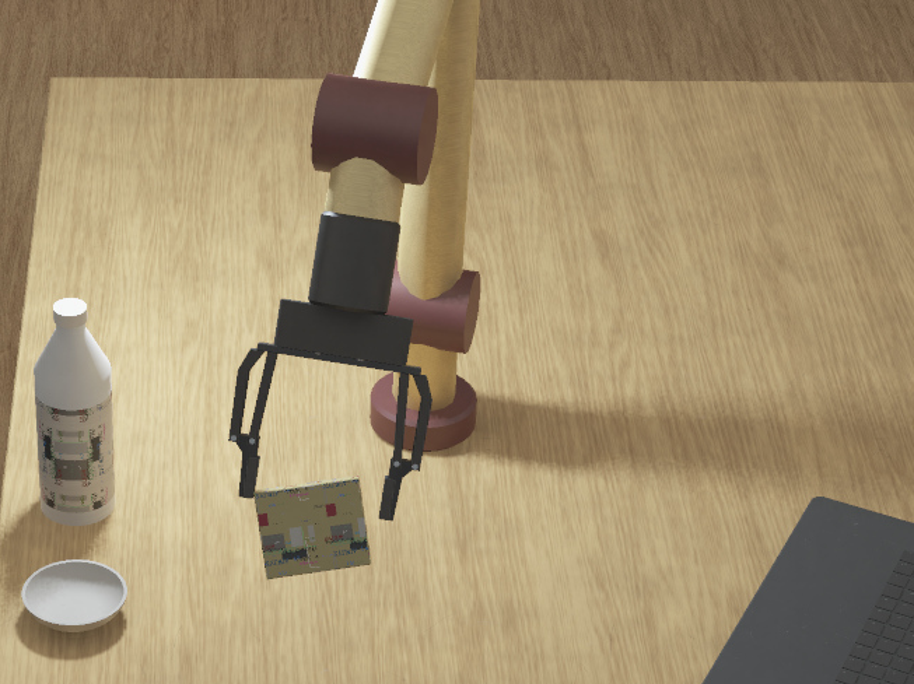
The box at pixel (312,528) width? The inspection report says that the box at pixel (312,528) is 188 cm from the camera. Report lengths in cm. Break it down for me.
Depth = 188.0 cm, as given
Edge pixels: (261, 535), (365, 519)
Size in the image = sqrt((365 - 261)^2 + (535 - 519)^2) = 105 px
Focal length ≈ 2720 px
Real size = depth * size in the image / focal length = 188.0 * 105 / 2720 = 7.3 cm
